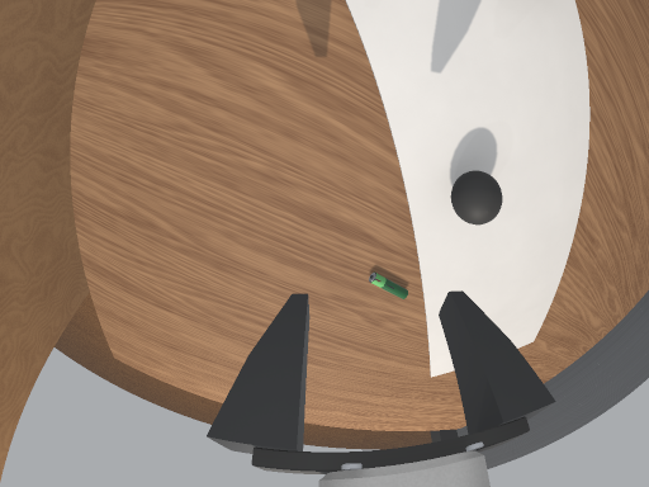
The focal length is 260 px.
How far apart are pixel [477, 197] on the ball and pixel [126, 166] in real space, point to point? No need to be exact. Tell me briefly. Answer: Pixel [477, 197] on the ball and pixel [126, 166] are 28 cm apart.
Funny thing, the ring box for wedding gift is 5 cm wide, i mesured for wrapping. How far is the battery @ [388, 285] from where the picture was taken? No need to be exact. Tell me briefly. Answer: The camera depth at the battery @ [388, 285] is 24 cm.
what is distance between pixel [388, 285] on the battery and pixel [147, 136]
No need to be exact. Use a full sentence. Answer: From pixel [388, 285] on the battery to pixel [147, 136] it is 25 cm.
